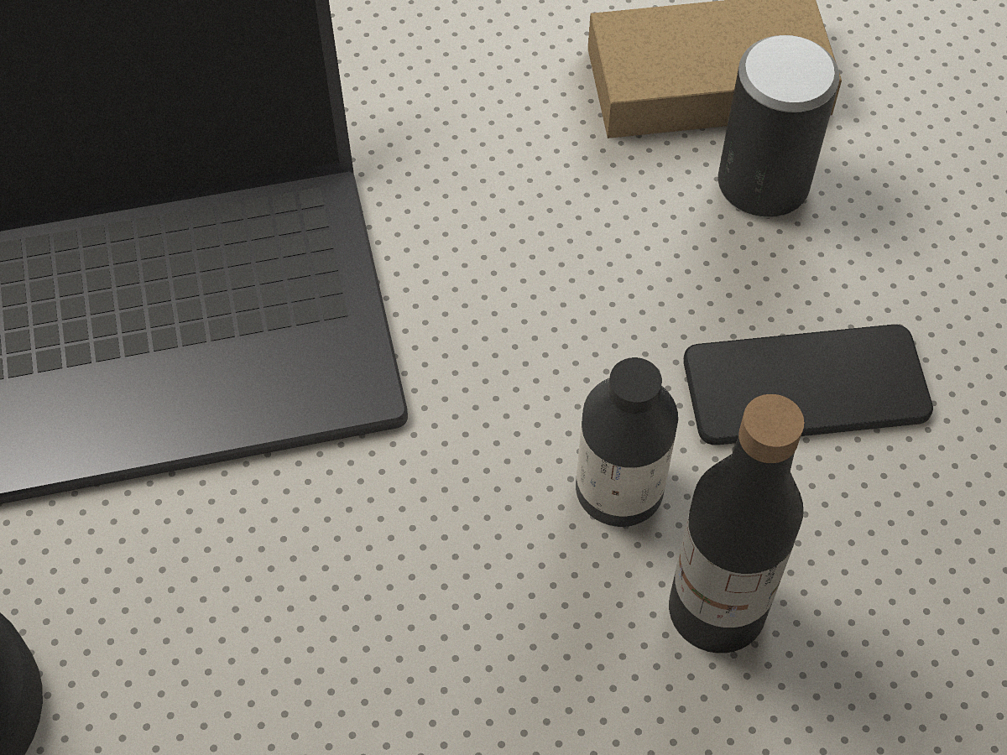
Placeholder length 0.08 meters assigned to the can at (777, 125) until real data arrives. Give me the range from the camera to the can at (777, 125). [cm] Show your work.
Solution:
Real size ≈ 13.2 cm
Edges: (760, 217), (796, 36)
Apparent size = √((796 − 760)² + (217 − 36)²) = 185 px
Focal length ≈ 1640 px
Distance from the camera = focal length × real size ÷ apparent size = 1640 × 13.2 ÷ 185 = 117.0 cm
